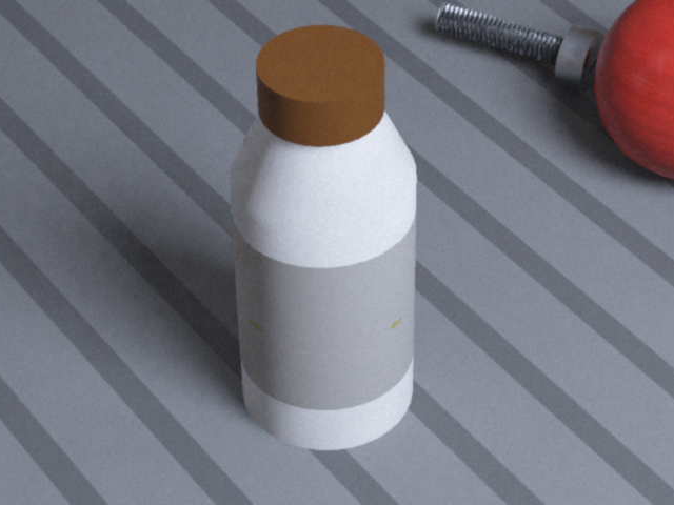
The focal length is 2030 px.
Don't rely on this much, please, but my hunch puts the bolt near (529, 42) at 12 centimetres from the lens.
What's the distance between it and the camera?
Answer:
63.6 centimetres
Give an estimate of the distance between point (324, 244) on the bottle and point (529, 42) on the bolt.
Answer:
18.2 centimetres
